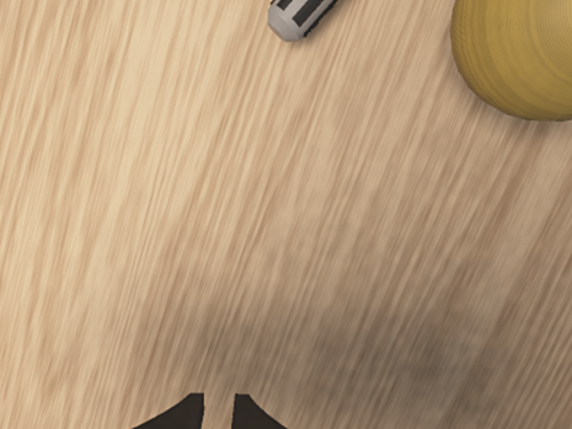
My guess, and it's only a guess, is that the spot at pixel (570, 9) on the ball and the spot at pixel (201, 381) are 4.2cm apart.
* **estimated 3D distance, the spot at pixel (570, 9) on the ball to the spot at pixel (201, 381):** 16.8cm
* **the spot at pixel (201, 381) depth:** 19.7cm
